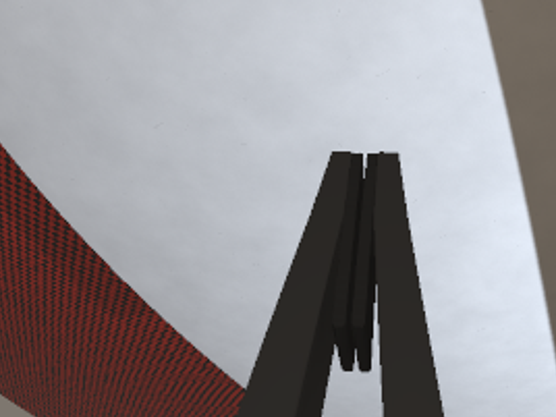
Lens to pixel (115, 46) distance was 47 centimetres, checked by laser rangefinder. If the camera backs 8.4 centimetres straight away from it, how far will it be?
55.4 centimetres
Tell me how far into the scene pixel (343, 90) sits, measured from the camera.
Approximately 46.2 centimetres
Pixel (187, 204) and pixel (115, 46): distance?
Approximately 19.6 centimetres
